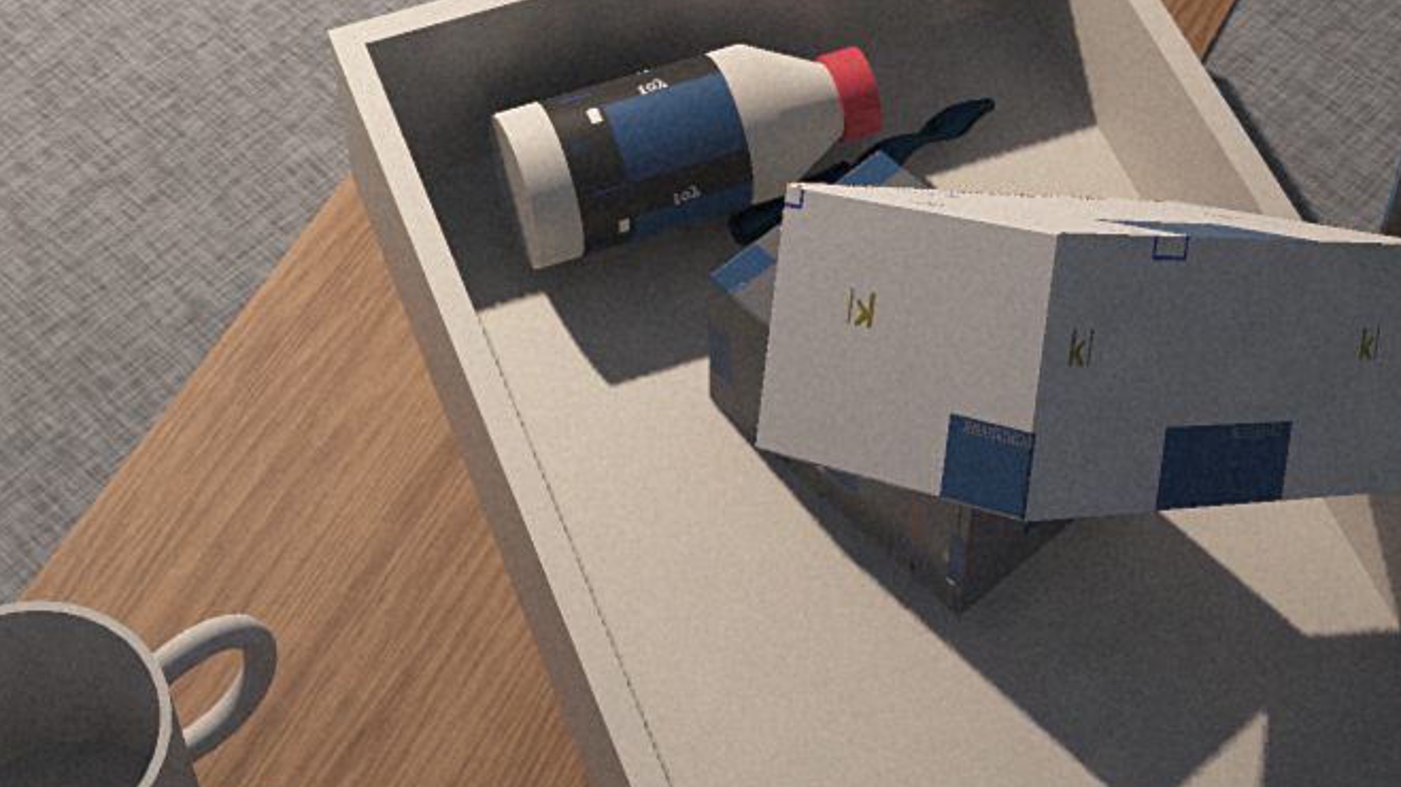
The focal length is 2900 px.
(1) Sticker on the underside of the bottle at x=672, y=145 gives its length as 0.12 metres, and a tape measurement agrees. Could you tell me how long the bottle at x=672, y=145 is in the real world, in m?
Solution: It's 0.12 metres, as stated.
